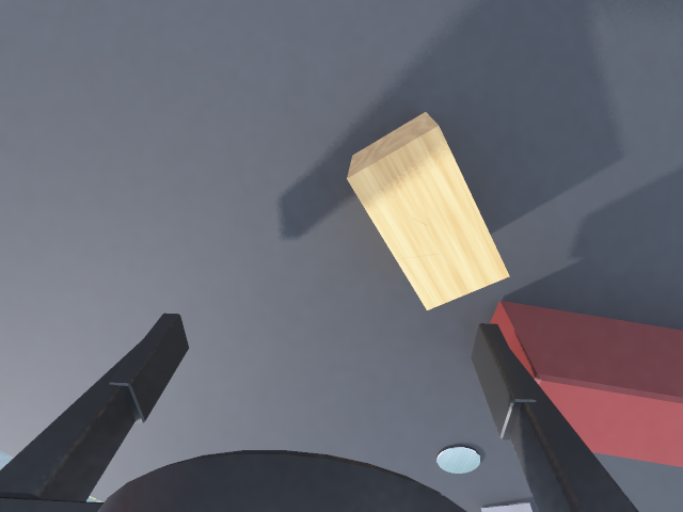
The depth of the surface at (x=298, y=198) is 13.5 cm.
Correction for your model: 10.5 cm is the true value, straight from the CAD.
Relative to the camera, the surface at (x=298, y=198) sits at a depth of 10.5 cm.
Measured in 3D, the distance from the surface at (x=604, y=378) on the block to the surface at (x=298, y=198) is 9.2 cm.
